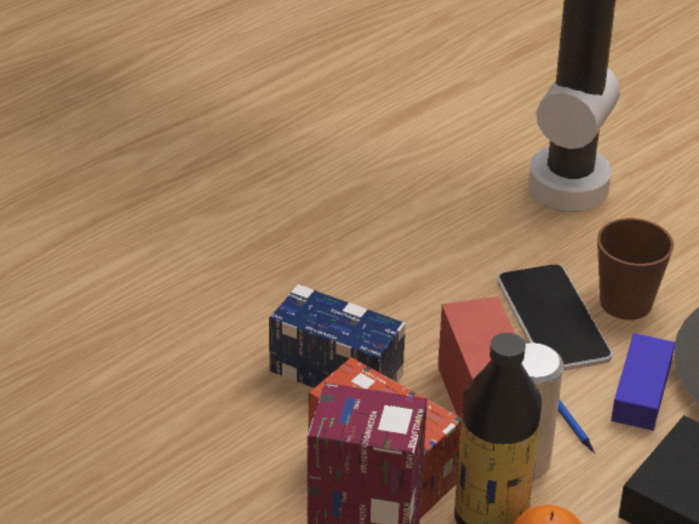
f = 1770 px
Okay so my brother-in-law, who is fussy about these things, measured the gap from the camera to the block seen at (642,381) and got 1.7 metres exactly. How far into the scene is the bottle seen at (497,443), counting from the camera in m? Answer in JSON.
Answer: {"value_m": 1.5}
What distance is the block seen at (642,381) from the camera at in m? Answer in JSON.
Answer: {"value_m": 1.7}
